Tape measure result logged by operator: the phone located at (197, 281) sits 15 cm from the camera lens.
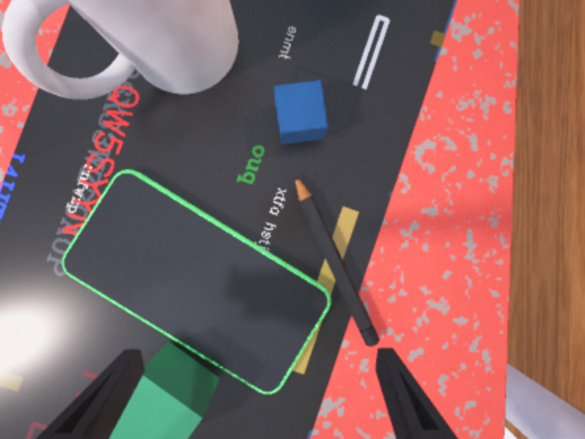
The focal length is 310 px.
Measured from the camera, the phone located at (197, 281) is 15 cm away.
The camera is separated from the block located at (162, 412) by 13 cm.
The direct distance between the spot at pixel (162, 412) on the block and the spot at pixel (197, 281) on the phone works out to 5 cm.
